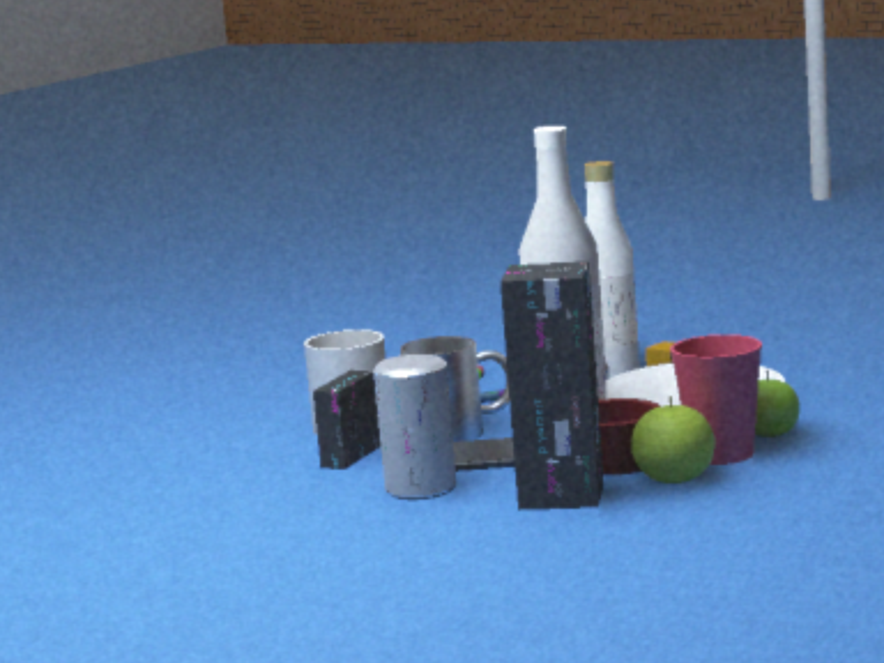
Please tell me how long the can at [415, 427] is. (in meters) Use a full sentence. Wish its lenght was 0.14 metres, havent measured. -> The true length of the can at [415, 427], not its pixel size, is 0.13 metres.
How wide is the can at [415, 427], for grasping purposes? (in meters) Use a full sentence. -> The width across the can at [415, 427] works out to 0.06 metres.
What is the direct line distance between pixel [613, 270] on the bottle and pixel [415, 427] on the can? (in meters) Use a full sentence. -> As the crow flies, pixel [613, 270] on the bottle to pixel [415, 427] on the can is 0.42 metres.
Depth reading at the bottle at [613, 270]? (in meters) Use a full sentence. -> In camera coordinates, the bottle at [613, 270] has a depth of 2.35 metres.
